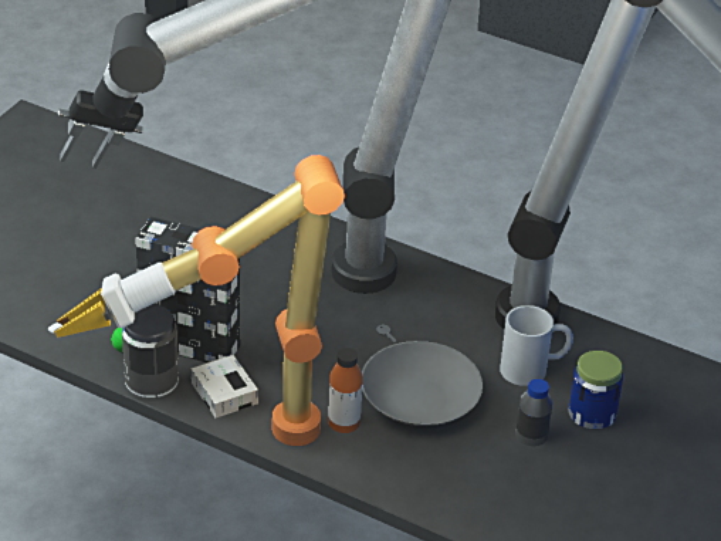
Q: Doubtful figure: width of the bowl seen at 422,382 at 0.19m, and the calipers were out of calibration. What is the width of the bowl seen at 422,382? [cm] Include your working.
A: Distance ≈ 287.8 cm
Edge pixels: (362, 383), (481, 383)
Size in pixels = 481 - 362 = 119 px
Focal length ≈ 1890 px
Real size = distance · size in pixels / focal length = 287.8 · 119 / 1890 = 18.1 cm
